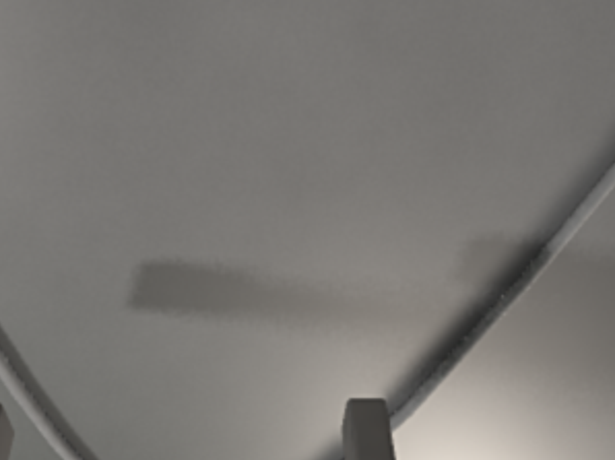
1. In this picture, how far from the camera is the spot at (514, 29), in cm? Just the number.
13.7
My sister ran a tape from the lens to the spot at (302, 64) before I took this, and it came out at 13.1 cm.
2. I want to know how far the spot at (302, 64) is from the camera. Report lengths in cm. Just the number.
13.1
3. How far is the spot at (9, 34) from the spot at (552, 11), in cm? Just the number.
9.8
